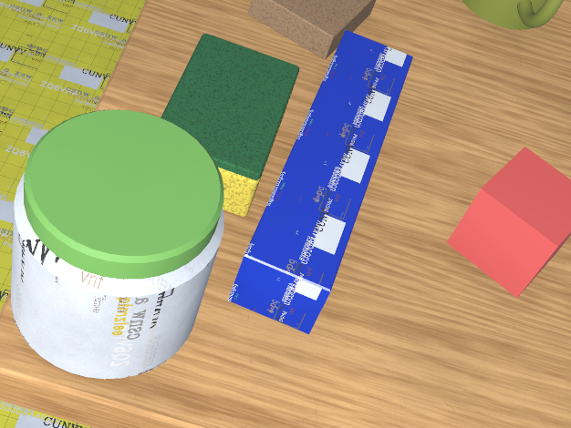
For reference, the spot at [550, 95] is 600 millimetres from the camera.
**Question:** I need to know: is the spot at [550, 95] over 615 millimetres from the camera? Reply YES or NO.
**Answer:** NO.

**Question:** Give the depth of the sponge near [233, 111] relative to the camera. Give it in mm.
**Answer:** 470 millimetres.

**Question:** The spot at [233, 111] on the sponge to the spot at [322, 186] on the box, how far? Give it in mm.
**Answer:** 62 millimetres.

